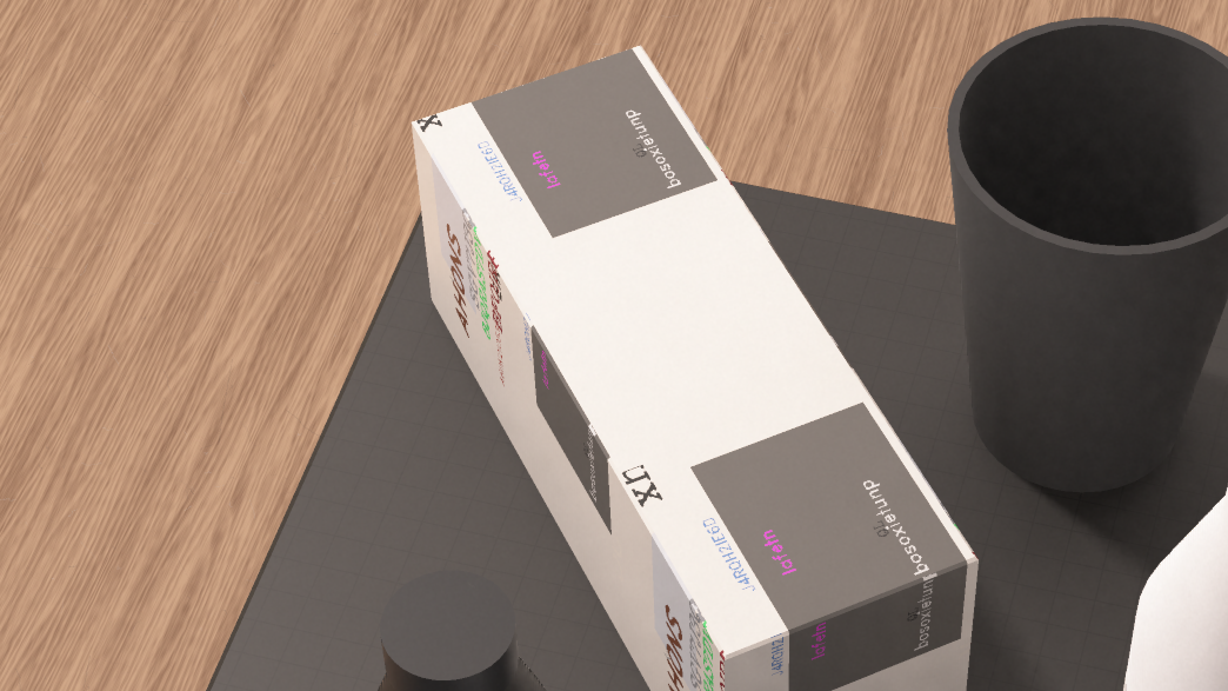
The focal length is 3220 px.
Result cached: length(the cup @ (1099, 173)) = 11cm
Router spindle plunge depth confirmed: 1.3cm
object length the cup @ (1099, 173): 11cm.
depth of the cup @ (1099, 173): 75.4cm.
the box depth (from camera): 69.1cm.
